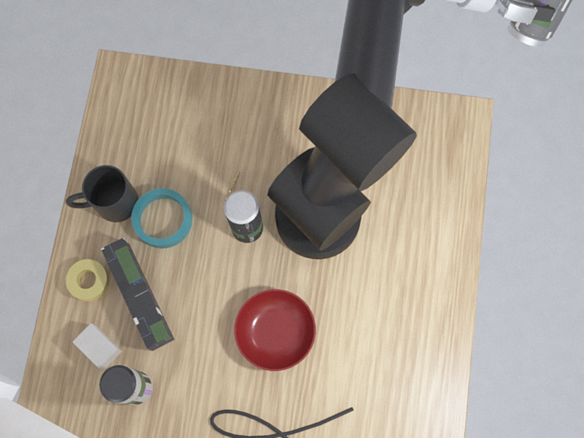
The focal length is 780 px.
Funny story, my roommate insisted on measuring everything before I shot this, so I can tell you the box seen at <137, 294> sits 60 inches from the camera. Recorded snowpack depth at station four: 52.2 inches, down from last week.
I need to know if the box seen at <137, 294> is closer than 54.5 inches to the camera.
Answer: No.
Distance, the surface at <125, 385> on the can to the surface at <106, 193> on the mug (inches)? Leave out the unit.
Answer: 17.5
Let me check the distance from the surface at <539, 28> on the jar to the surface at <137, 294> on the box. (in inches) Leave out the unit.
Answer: 38.1
